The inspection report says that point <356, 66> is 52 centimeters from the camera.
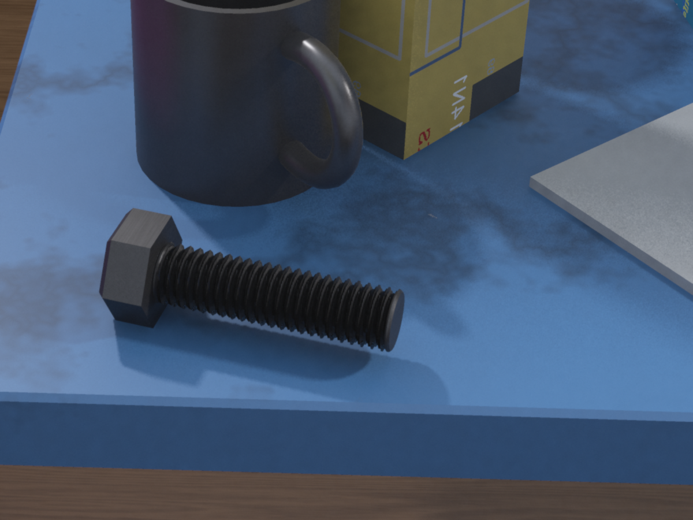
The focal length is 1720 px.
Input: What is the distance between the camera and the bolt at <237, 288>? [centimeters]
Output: 44.2 centimeters
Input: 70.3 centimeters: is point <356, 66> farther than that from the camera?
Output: no
